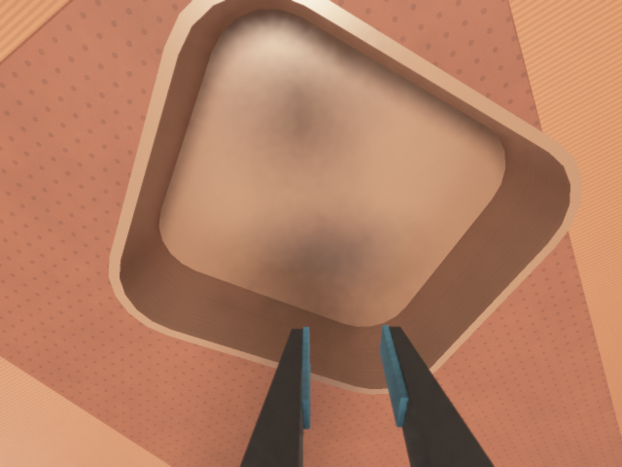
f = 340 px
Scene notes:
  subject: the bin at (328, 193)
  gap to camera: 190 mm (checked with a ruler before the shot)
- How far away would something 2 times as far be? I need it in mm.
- That would be 380 mm.
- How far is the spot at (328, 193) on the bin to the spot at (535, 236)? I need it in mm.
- It comes to 103 mm.
